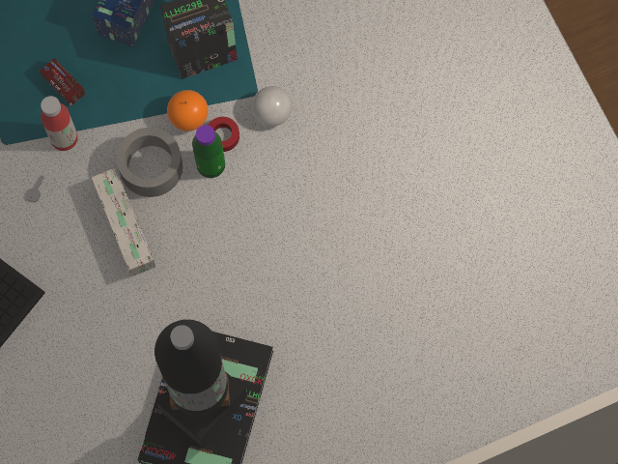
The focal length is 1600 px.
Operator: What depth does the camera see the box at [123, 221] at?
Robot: The distance from the camera to the box at [123, 221] is 2.6 meters.
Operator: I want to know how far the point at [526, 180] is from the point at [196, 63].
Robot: The direct distance between the point at [526, 180] and the point at [196, 63] works out to 0.58 meters.
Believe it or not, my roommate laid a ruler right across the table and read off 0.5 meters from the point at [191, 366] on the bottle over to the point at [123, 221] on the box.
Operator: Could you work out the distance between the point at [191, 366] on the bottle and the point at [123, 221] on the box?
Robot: The distance from the point at [191, 366] on the bottle to the point at [123, 221] on the box is 0.5 meters.
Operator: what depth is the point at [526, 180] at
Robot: The point at [526, 180] has a depth from the camera of 2.67 meters.
